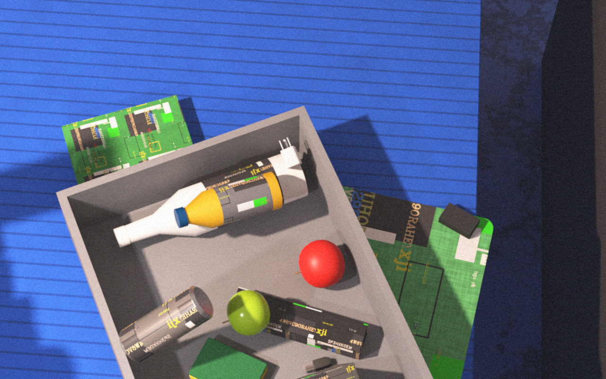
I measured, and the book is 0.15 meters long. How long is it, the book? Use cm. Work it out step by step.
Real size ≈ 15.0 cm (your figure)
So the length is 15.0 cm.
